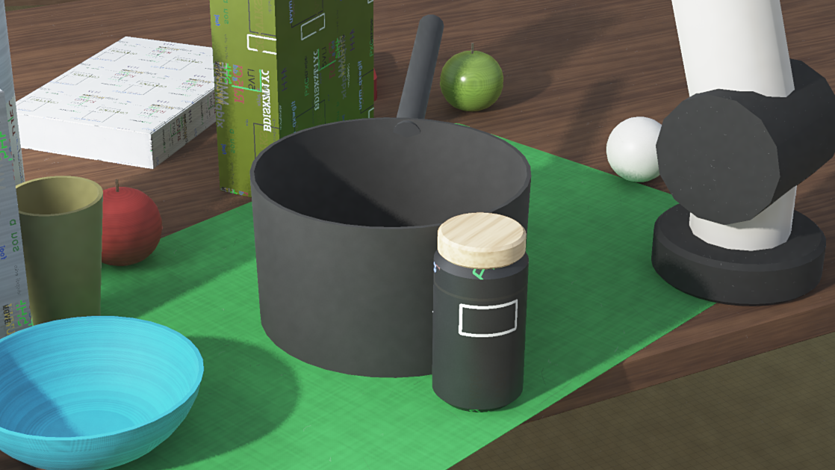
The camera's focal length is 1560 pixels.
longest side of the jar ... 13.1 centimetres
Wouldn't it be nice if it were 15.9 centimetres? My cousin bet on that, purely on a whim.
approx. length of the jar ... 13.1 centimetres
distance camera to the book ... 145.8 centimetres
